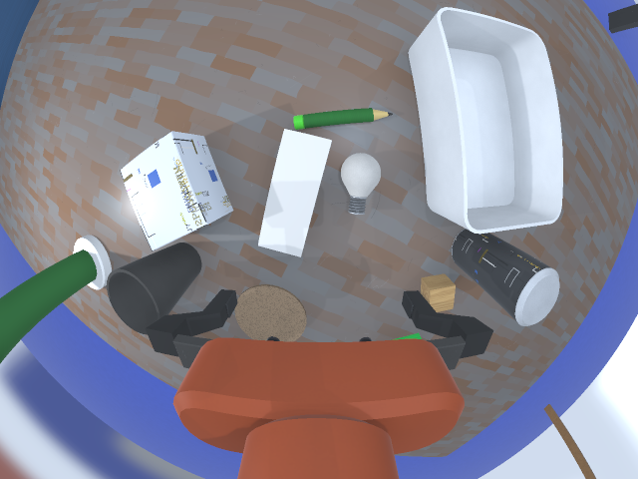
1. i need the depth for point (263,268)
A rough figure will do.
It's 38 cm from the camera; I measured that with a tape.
38 cm
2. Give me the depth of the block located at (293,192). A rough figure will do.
Approximately 31 cm
